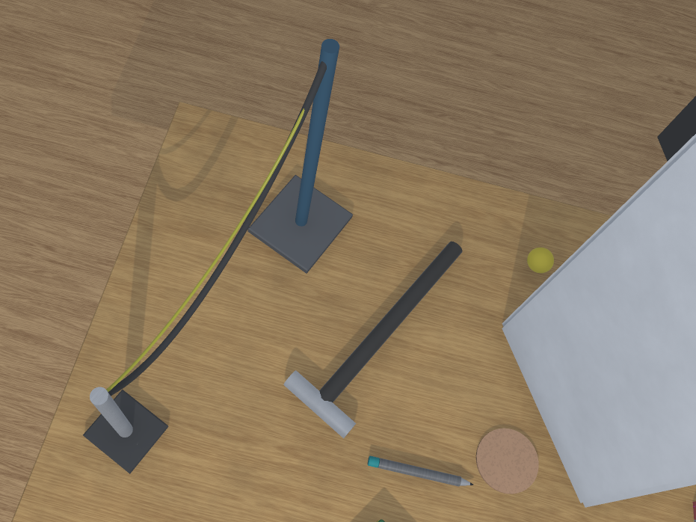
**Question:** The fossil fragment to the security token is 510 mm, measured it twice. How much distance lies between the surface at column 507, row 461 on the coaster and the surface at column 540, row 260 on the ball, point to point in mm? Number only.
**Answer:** 300

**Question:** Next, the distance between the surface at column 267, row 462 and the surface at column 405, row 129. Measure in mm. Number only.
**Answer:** 1452

